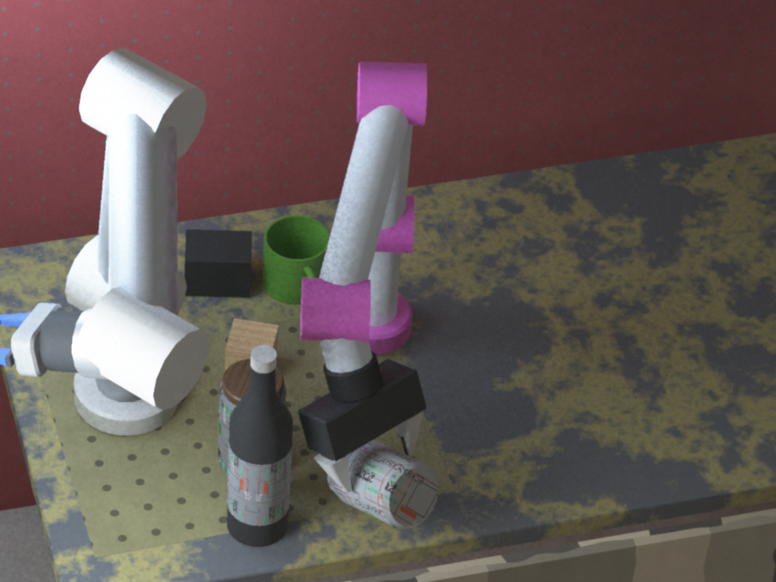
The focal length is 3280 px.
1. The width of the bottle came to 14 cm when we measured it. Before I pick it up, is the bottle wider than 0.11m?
yep
